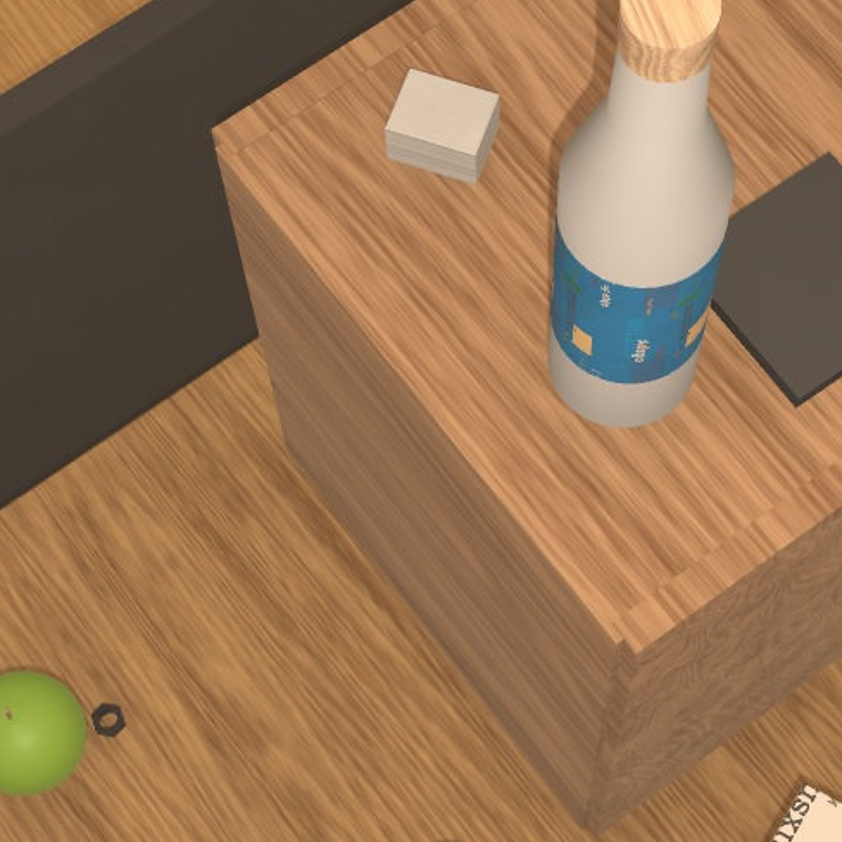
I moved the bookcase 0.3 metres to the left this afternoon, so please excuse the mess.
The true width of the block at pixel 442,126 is 0.043 metres.
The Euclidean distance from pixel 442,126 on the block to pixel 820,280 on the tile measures 0.166 metres.
